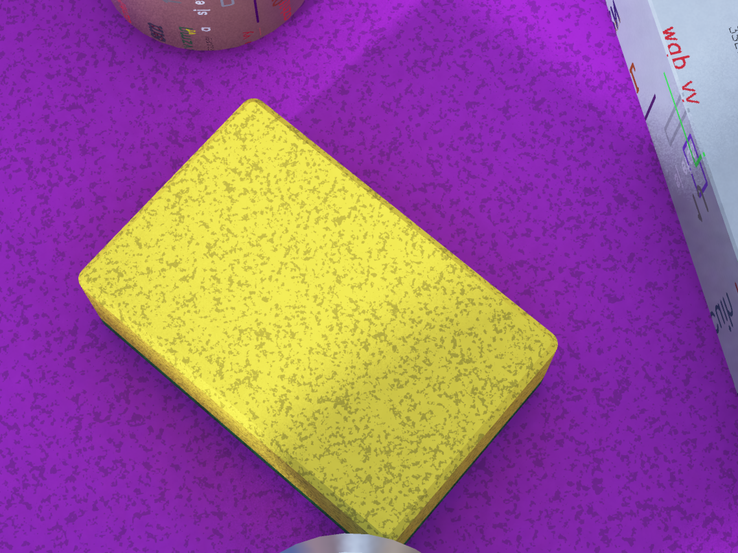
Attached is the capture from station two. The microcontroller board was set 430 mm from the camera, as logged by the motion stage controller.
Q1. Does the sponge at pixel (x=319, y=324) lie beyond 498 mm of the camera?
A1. No.

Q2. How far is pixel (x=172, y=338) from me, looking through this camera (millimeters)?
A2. 388 mm.

